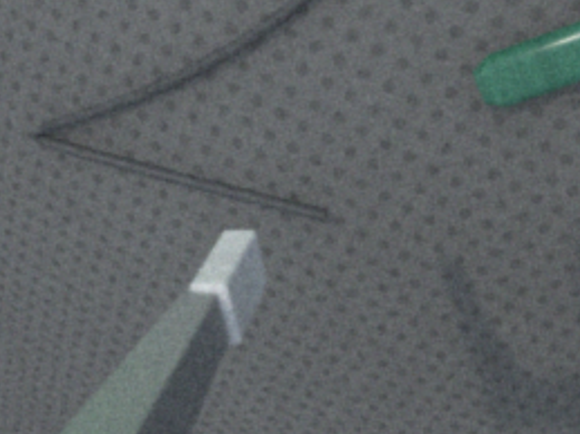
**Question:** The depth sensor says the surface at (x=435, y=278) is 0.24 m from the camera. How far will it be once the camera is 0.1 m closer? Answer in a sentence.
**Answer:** That comes to 0.14 m.

